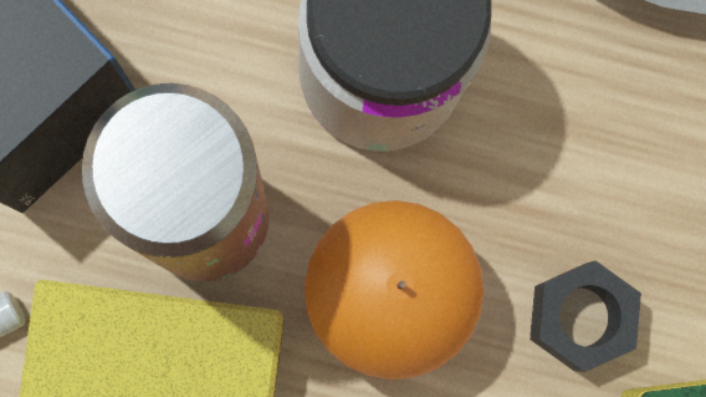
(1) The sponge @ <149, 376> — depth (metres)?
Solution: 0.449 m
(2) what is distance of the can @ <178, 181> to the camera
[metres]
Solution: 0.349 m
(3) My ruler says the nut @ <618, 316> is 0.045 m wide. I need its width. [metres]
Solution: 0.045 m
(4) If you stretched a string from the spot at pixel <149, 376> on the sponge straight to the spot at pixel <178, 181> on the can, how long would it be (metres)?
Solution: 0.118 m
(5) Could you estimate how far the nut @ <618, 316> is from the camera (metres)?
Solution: 0.452 m
